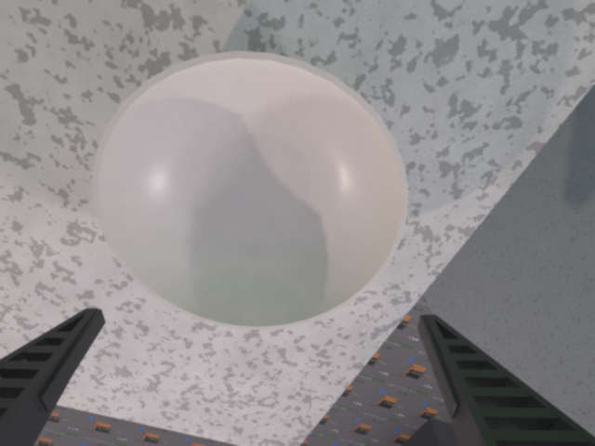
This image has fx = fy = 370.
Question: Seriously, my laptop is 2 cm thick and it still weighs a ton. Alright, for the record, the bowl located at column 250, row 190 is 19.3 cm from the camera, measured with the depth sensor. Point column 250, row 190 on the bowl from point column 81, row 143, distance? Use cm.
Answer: 8.6 cm

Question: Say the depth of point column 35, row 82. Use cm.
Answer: 16.7 cm

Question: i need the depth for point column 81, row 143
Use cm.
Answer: 18.1 cm

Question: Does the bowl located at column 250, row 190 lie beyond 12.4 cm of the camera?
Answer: Yes

